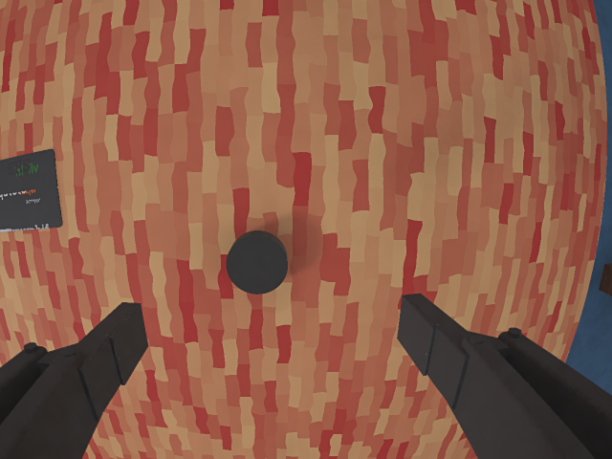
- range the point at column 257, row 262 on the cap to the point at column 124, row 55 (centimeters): 15.2
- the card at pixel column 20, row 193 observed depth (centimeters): 17.9
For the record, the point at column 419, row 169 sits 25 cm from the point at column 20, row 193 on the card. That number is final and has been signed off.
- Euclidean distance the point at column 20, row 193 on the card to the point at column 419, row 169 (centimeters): 25
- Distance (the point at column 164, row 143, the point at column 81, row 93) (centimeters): 6.5
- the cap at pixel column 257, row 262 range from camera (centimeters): 17.5
